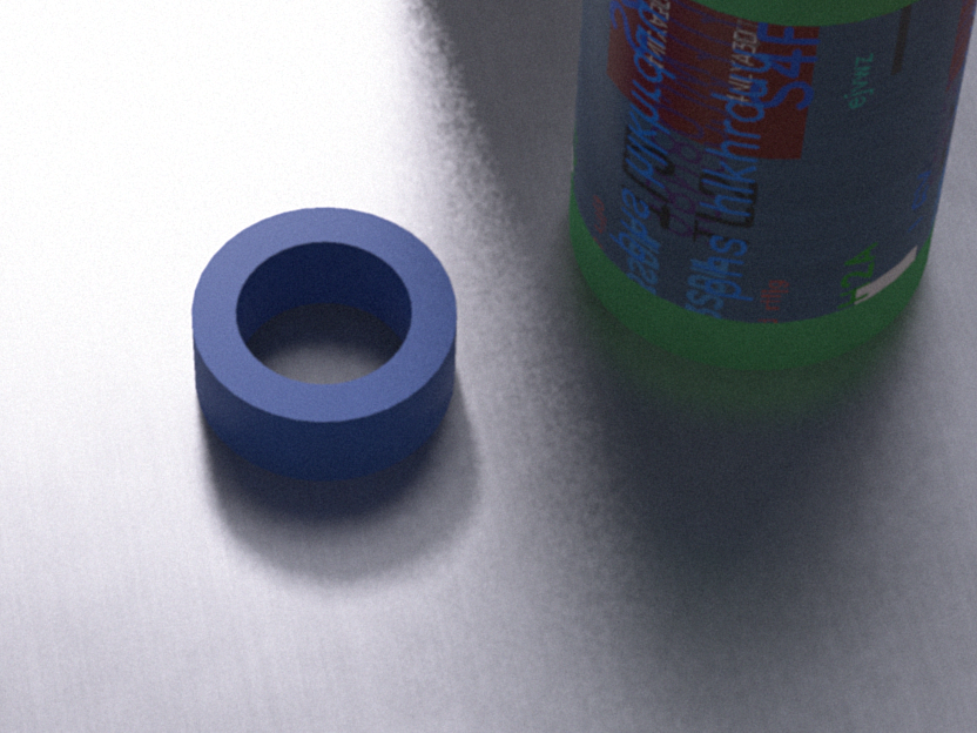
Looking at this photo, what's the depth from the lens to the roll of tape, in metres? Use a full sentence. The roll of tape is at a depth of 0.747 metres.
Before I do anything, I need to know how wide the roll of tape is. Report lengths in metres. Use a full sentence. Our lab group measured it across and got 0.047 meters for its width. The span of the roll of tape from edge to edge is 0.047 metres.
